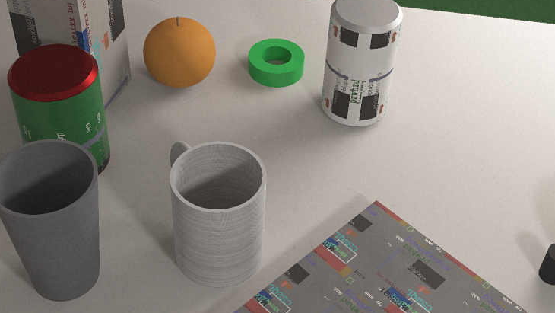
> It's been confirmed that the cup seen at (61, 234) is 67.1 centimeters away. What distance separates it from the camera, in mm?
The camera is 671 mm from the cup seen at (61, 234).
